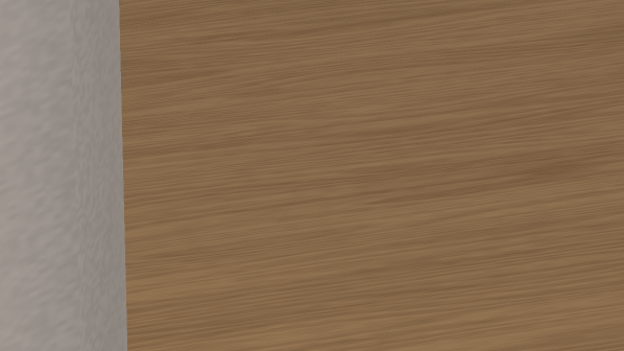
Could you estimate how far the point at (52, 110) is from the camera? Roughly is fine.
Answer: 43cm
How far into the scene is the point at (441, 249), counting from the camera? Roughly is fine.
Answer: 314cm
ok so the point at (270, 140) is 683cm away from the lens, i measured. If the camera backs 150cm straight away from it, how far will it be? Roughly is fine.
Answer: 833cm
